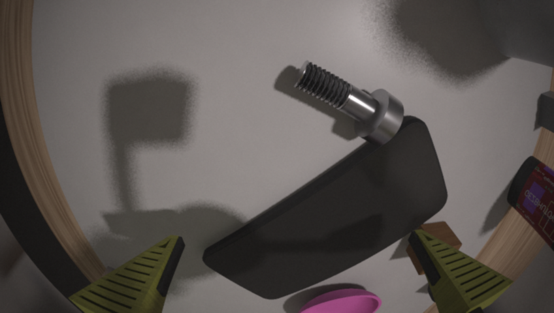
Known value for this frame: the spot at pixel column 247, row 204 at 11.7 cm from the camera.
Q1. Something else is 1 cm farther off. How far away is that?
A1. 12.7 cm.

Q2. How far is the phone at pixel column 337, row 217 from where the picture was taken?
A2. 11.1 cm.

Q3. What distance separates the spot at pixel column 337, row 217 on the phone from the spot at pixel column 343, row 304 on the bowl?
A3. 13.2 cm.

